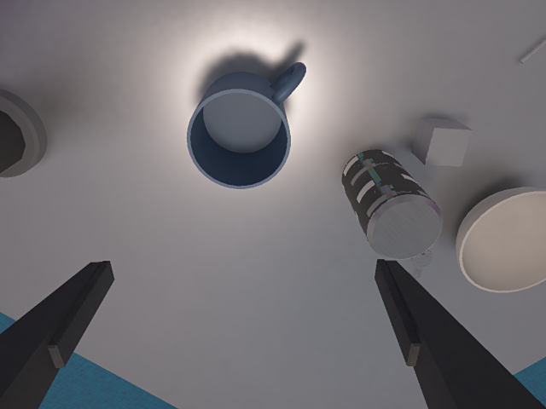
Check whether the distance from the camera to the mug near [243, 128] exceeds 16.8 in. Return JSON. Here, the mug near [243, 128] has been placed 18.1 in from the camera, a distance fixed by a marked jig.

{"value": true}

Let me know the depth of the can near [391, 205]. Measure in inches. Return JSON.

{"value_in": 14.3}

